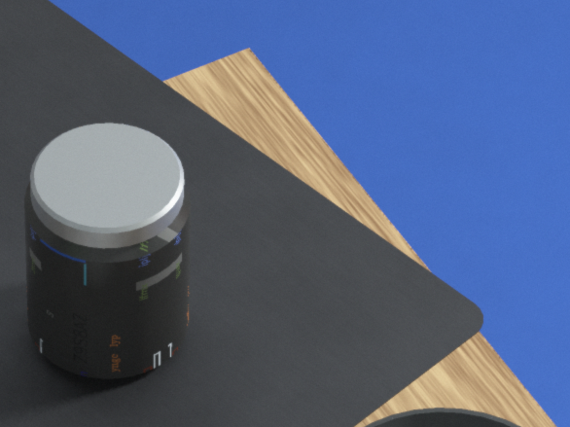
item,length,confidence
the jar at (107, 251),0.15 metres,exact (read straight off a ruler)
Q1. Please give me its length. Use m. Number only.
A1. 0.15

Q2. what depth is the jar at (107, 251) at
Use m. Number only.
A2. 2.73

